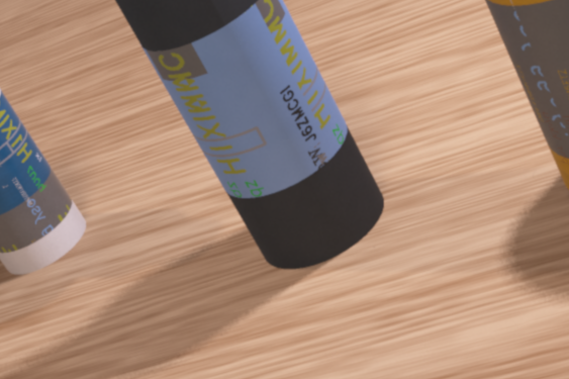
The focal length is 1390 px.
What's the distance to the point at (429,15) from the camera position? Around 29.7 inches.
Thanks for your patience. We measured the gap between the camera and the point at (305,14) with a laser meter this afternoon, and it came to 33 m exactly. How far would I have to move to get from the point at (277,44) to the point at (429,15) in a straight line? Around 8.5 inches.
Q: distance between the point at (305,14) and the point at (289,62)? Around 11 inches.
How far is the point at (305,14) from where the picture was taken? 33 m can't be right. It looks like about 33 inches.
